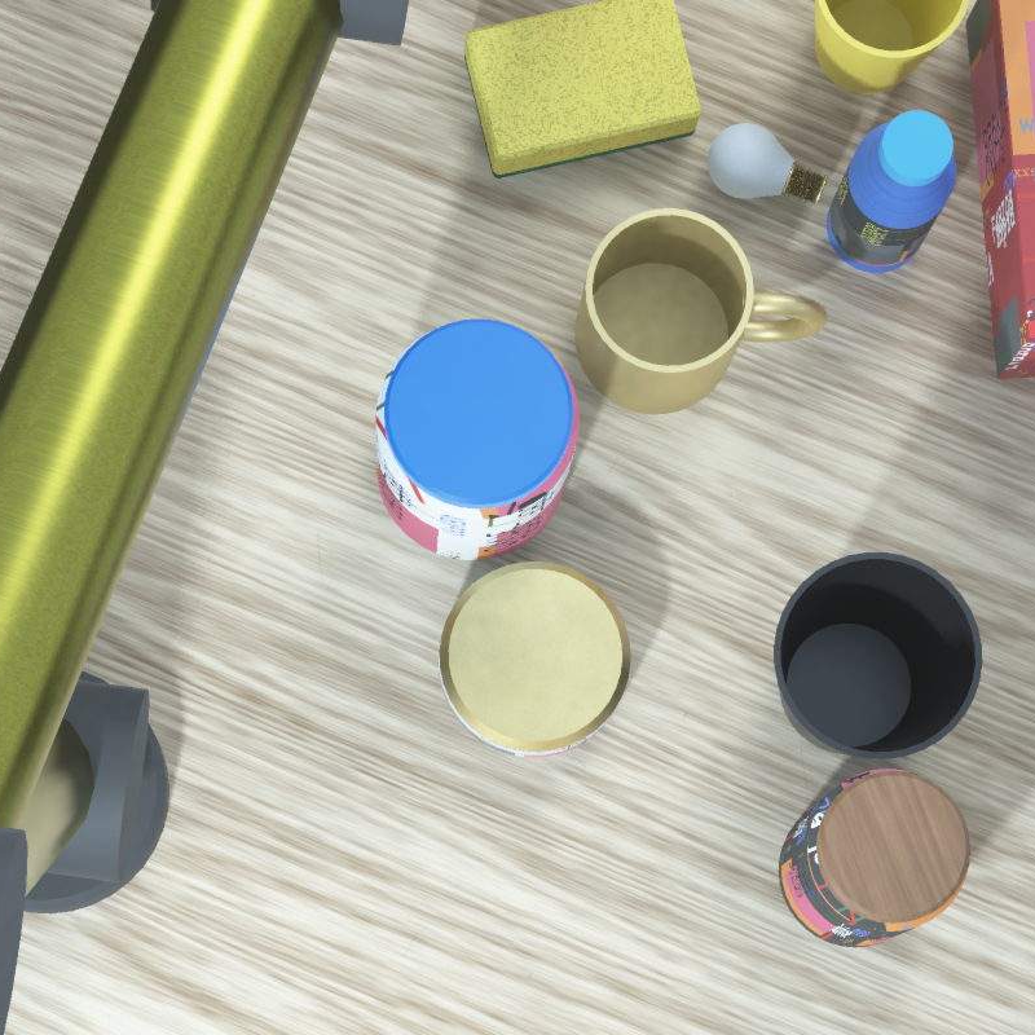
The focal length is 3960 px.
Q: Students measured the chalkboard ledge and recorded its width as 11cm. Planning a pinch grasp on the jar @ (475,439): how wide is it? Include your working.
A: Depth ≈ 166.5 cm
Edges: (377, 439), (577, 439)
Apparent span = 577 - 377 = 200 px
True span = depth * apparent span / focal length = 166.5 * 200 / 3960 = 8.4 cm
